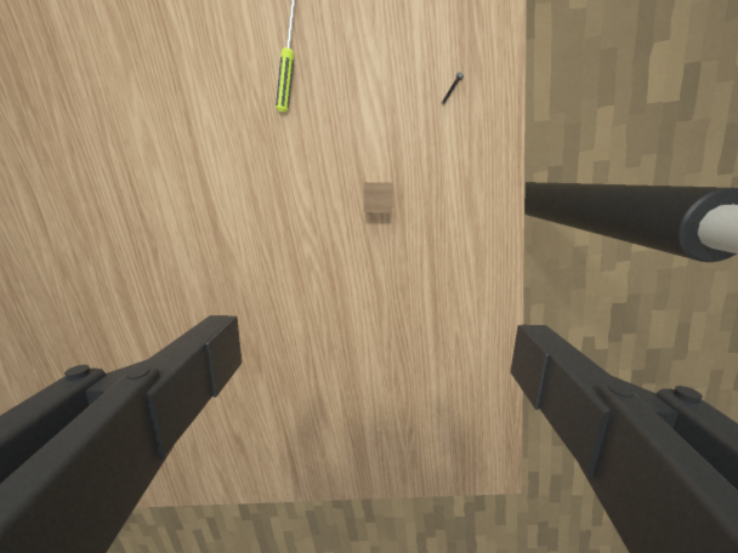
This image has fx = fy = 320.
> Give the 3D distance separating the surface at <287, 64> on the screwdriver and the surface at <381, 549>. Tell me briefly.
The distance is about 83.2 inches.
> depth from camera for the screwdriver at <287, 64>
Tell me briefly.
About 13.9 inches.
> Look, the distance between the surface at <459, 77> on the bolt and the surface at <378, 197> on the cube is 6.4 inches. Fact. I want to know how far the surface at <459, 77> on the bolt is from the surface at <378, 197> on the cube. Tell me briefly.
I'll go with the given 6.4 inches.
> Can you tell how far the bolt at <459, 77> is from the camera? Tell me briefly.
That's 13.9 inches.
